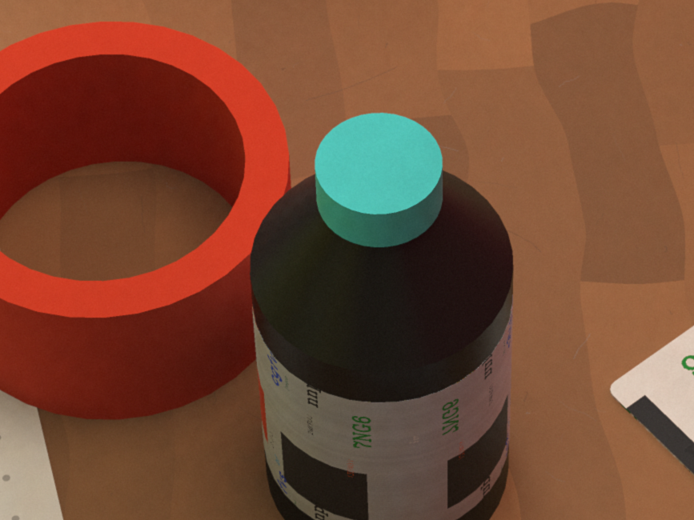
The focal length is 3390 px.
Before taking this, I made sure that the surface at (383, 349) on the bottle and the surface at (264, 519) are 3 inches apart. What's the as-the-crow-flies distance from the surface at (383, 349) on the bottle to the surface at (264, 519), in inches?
3 inches.
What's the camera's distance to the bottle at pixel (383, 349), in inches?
24 inches.
